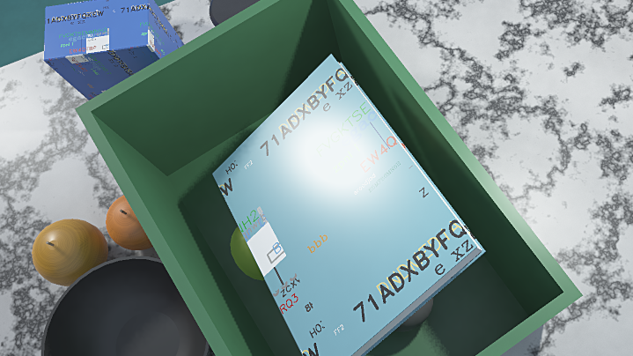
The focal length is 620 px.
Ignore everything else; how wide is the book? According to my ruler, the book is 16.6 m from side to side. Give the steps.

16.6 m can't be right, so I'll go by the picture.
Distance: about 51.4 cm
Opposite edges: (261, 272), (412, 156)
Size in the image = sqrt((412 - 261)^2 + (272 - 156)^2) = 190 px
Real size = distance * size in the image / focal length = 51.4 * 190 / 620 = 15.8 cm
